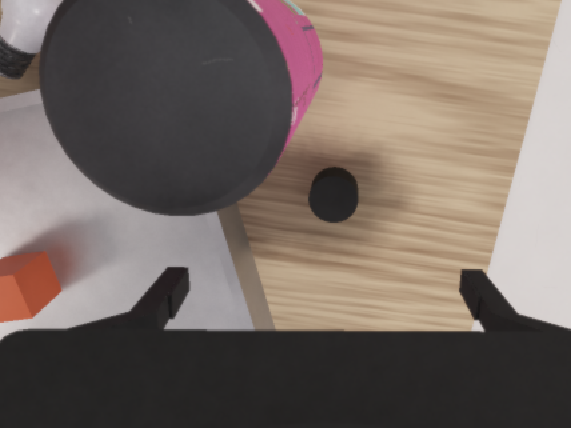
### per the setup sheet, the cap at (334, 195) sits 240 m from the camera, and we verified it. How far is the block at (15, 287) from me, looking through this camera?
266 mm from the camera.

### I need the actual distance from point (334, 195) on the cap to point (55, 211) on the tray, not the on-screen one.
My estimate is 158 mm.

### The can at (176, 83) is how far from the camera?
Depth: 116 mm.

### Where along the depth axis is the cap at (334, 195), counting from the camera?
I think there's been a mix-up: it looks like 235 mm, not 240 m.

